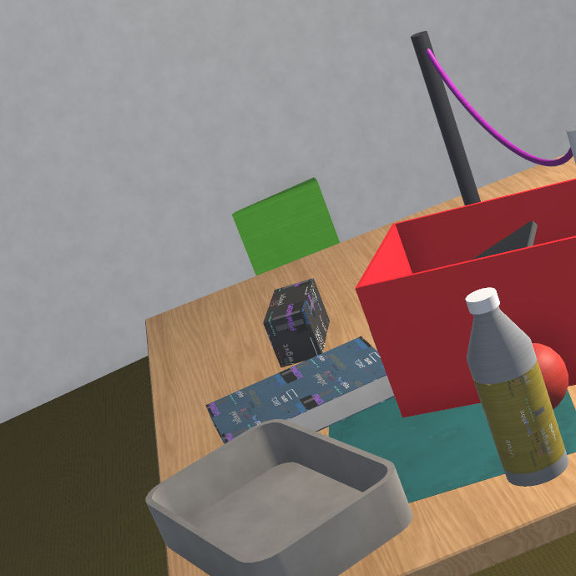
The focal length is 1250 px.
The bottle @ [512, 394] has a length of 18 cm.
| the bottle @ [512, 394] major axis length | 18 cm |
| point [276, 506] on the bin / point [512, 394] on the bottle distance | 28.5 cm |
